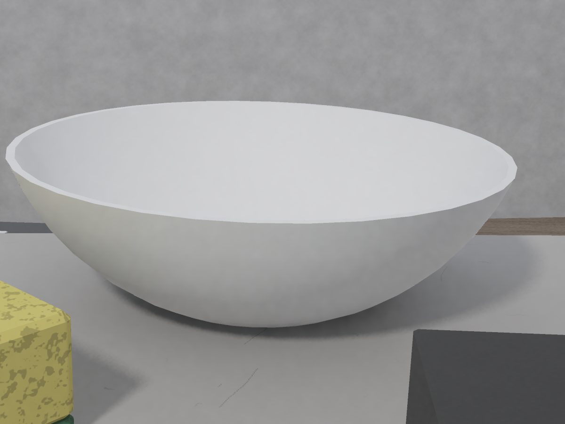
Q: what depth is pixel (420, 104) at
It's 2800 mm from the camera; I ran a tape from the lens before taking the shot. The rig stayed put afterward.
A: 2800 mm
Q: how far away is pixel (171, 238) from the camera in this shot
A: roughly 277 mm
